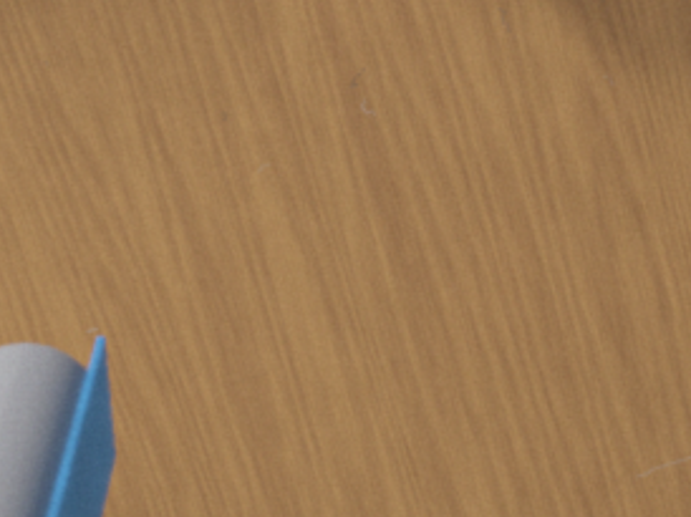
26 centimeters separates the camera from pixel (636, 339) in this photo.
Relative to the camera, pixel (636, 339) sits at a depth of 26 centimeters.
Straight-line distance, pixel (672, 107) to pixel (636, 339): 4 centimeters.
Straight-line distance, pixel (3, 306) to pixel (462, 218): 7.7 centimeters.
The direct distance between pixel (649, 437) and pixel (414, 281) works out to 5 centimeters.
